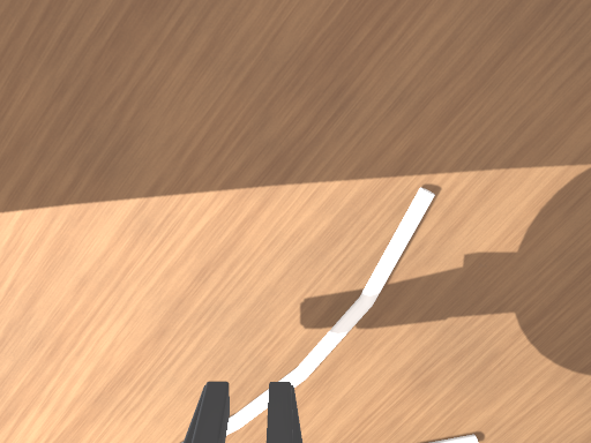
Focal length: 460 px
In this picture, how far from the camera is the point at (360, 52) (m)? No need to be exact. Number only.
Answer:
0.17
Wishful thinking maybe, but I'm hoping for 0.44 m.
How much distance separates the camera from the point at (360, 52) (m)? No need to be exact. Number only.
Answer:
0.17
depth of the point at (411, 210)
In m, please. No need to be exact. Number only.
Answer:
0.19
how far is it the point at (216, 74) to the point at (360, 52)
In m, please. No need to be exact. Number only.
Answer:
0.05
